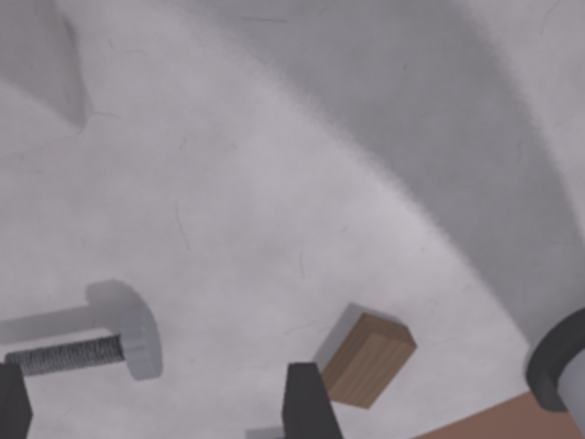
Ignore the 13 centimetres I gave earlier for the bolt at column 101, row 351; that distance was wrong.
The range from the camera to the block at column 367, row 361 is 31.2 centimetres.
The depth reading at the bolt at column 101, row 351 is 27.2 centimetres.
